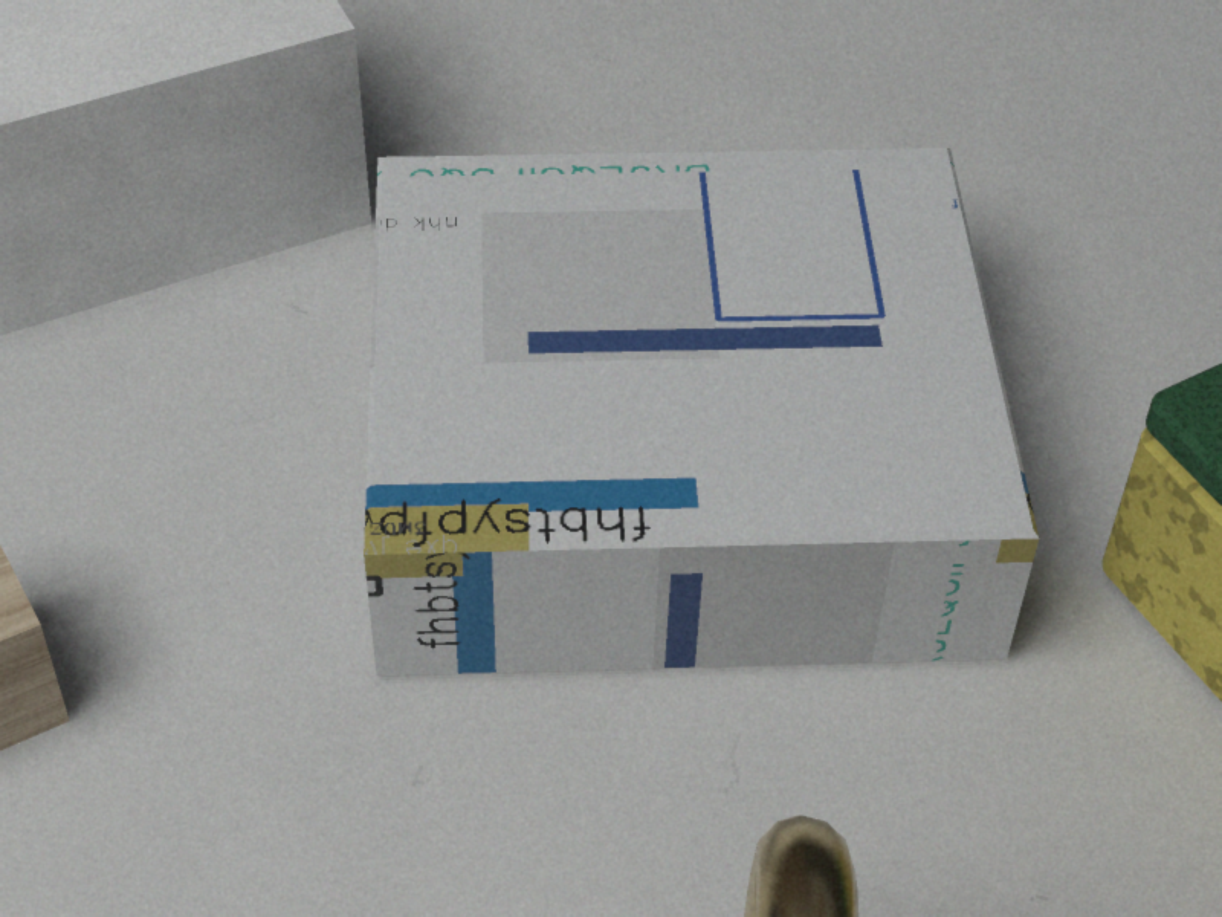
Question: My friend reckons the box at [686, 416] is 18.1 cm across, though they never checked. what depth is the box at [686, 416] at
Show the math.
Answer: Actual size ≈ 9.1 cm
Opposite edges: (368, 416), (1009, 406)
Size in the image = √((1009 - 368)² + (416 - 406)²) = 641 px
Focal length ≈ 2160 px
Distance from the camera = focal length × actual size / size in the image = 2160 × 9.1 / 641 = 30.7 cm
